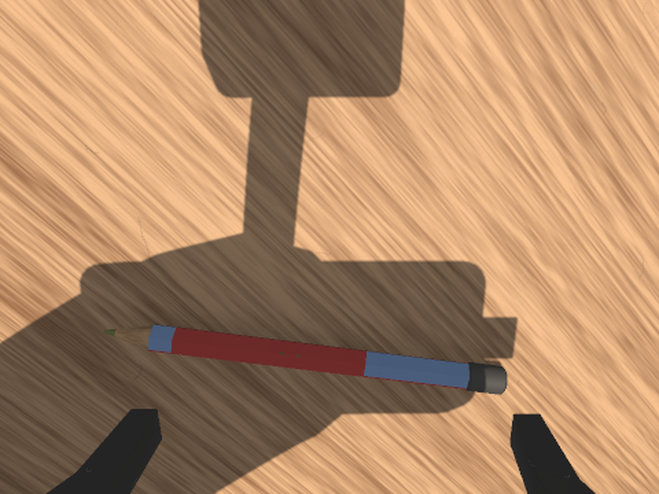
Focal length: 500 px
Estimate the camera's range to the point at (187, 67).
approx. 5.6 inches
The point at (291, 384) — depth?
approx. 7 inches
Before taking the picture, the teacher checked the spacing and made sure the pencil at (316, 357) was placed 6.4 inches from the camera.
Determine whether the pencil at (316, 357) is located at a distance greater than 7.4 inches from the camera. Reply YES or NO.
NO
